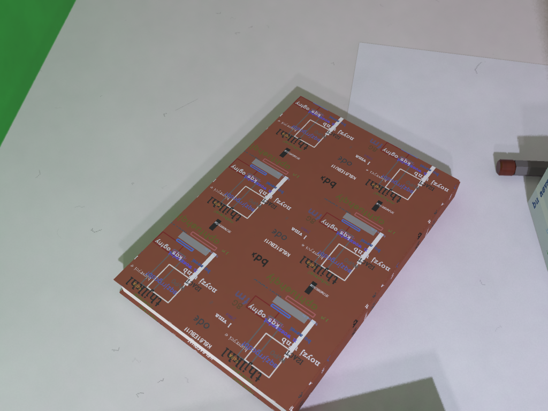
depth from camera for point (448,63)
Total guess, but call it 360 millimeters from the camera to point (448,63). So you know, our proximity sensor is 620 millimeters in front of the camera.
Looks like 470 millimeters.

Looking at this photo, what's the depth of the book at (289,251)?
Its depth is about 357 millimeters.

